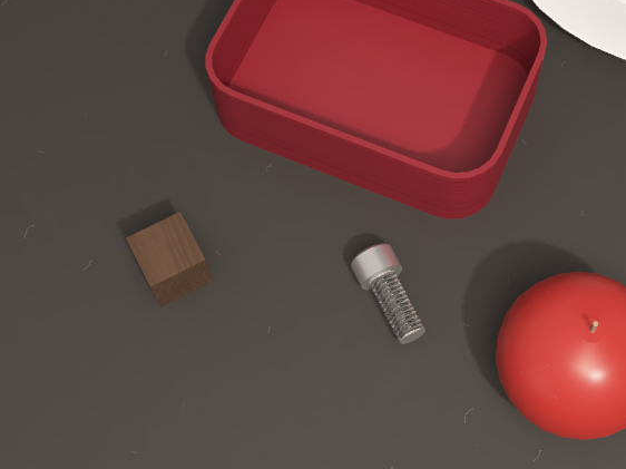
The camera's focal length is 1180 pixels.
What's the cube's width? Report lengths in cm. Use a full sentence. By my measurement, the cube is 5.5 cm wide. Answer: Edge to edge, the cube spans 5.5 cm.
